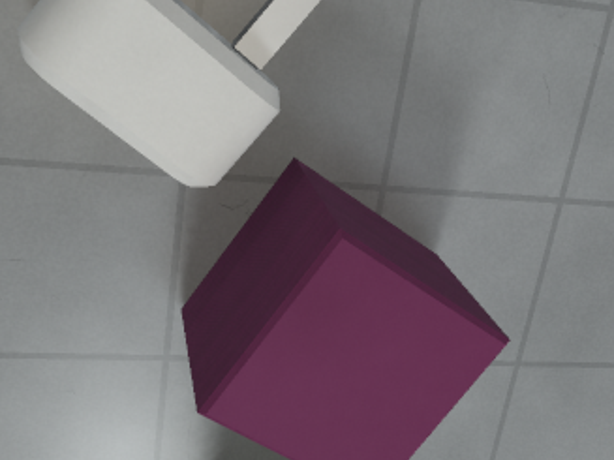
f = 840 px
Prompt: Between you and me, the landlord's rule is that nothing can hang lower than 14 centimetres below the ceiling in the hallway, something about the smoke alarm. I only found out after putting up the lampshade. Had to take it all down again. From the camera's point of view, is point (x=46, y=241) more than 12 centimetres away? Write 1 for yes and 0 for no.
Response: 1

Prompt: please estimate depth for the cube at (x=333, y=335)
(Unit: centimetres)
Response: 14.3 centimetres.

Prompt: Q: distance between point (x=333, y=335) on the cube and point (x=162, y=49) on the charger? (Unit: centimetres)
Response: 5.5 centimetres.

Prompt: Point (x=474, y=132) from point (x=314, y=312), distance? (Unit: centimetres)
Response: 6.2 centimetres.

